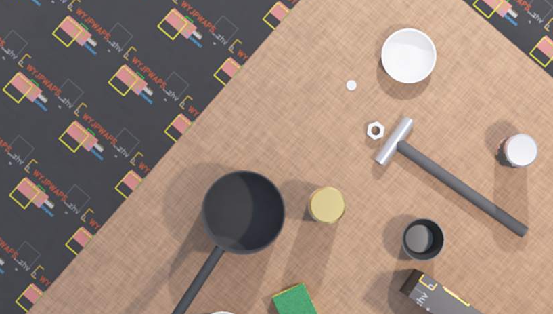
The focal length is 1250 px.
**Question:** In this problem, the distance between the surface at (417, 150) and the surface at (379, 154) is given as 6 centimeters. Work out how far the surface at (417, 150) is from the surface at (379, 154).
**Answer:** 6 centimeters

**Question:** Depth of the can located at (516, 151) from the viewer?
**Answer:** approx. 189 centimeters

